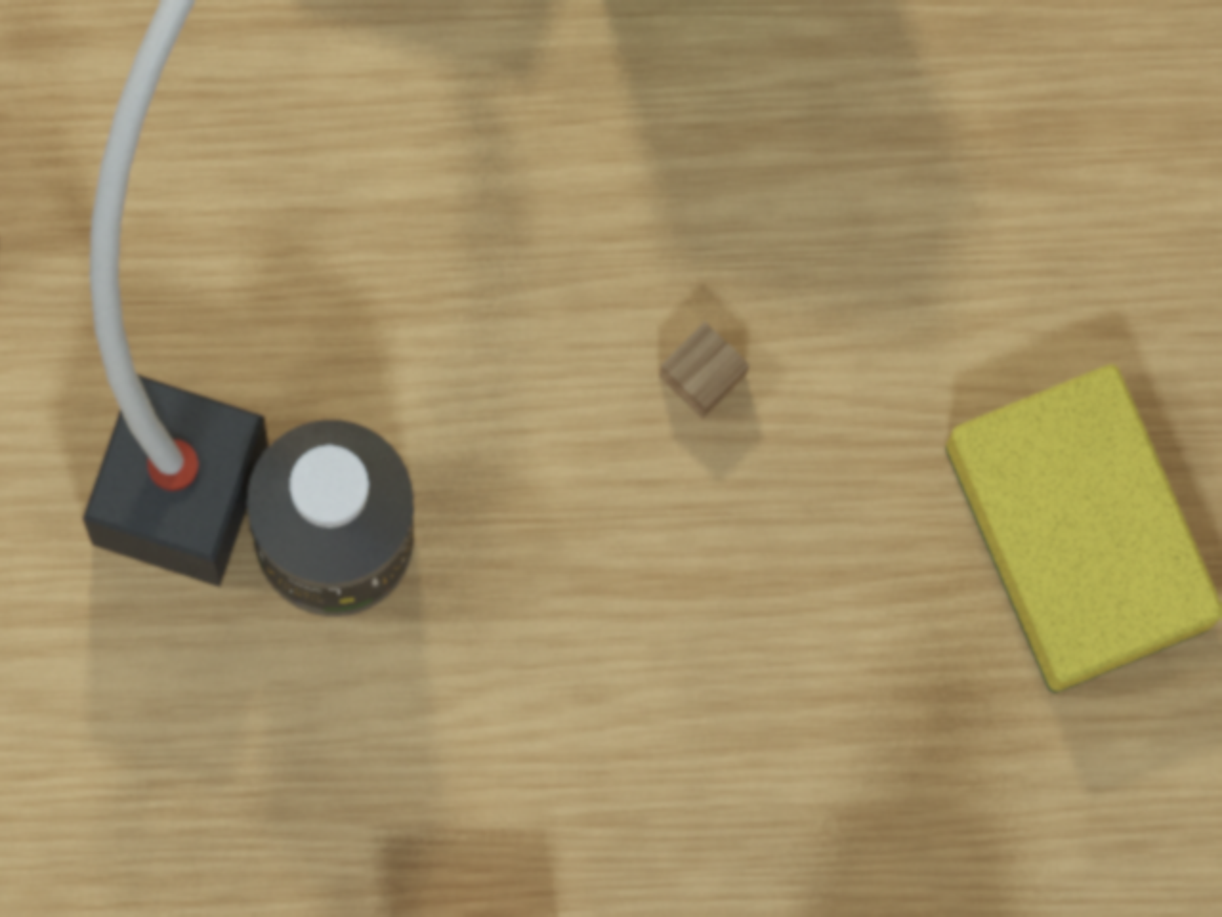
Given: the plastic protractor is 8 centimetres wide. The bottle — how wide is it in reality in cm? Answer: 7 centimetres
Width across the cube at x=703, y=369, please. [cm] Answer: 3 centimetres
